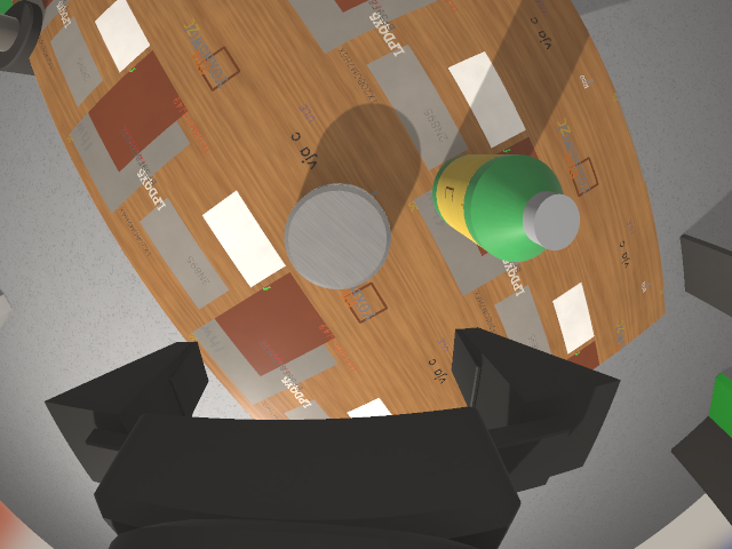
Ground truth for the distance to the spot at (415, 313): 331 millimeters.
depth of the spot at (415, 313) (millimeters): 331
